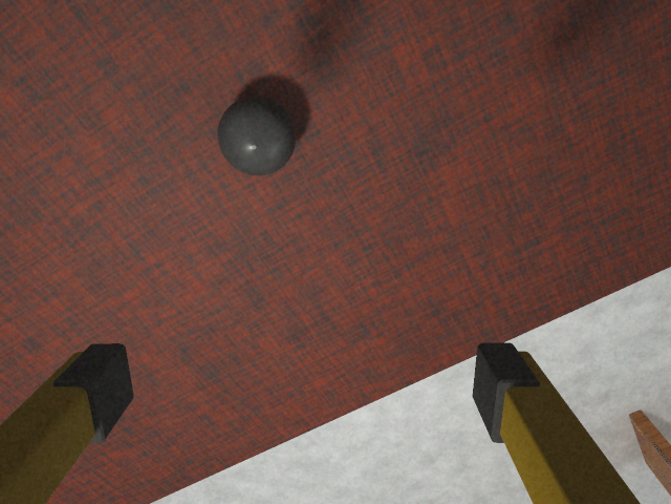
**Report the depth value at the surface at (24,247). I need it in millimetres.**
283 mm

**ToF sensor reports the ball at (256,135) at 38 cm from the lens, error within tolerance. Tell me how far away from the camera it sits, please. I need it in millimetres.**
380 mm

